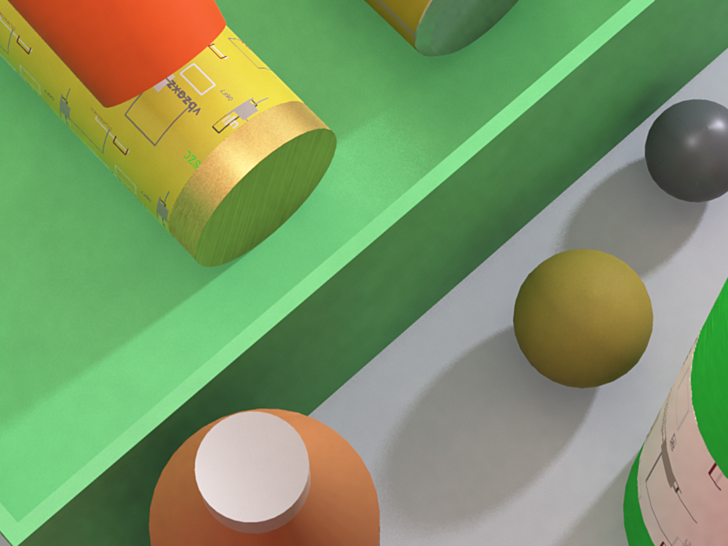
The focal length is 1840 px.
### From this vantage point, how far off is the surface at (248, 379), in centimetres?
60.4

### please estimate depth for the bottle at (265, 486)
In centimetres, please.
48.2

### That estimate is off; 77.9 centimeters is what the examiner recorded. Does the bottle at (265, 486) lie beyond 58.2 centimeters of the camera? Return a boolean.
True

